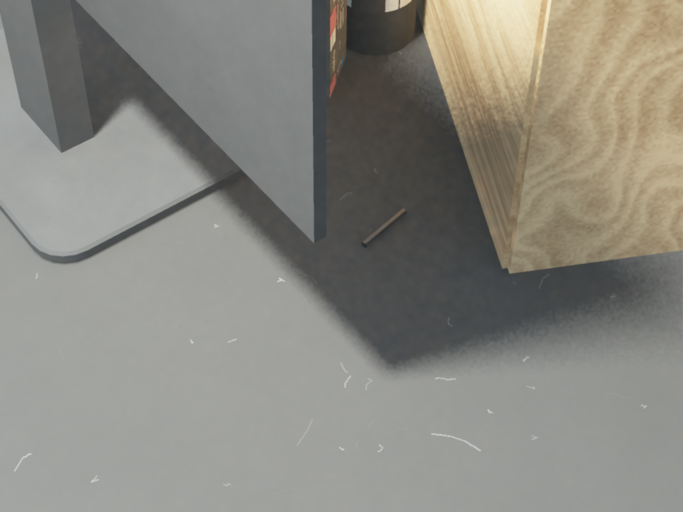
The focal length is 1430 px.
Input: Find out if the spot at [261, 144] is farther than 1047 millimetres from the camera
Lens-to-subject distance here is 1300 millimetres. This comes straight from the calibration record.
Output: yes
